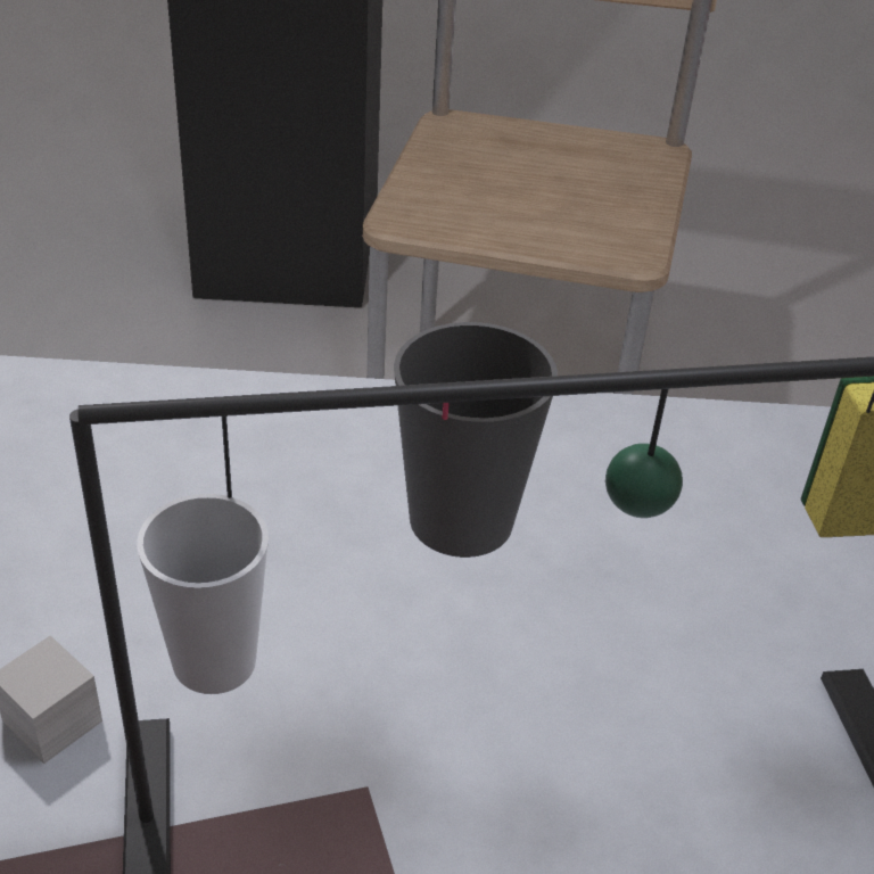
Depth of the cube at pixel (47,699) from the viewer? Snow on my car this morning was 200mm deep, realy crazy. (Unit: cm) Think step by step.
Real span ≈ 7.2 cm
Edge pixels: (8, 726), (86, 669)
Apparent span = √((86 - 8)² + (726 - 669)²) = 97 px
Focal length ≈ 1270 px
Depth = focal length × real span / apparent span = 1270 × 7.2 / 97 = 94.3 cm
